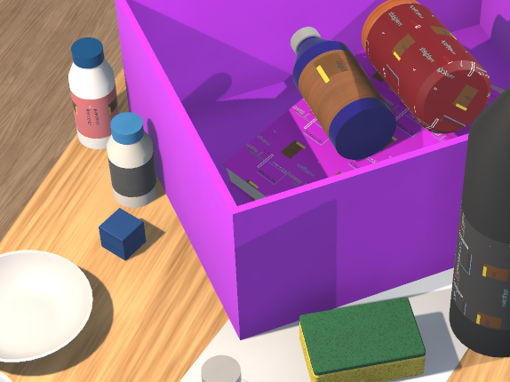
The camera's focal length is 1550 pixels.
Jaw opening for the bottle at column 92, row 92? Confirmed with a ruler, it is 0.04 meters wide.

0.04 meters wide.

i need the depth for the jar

1.33 meters from the camera.

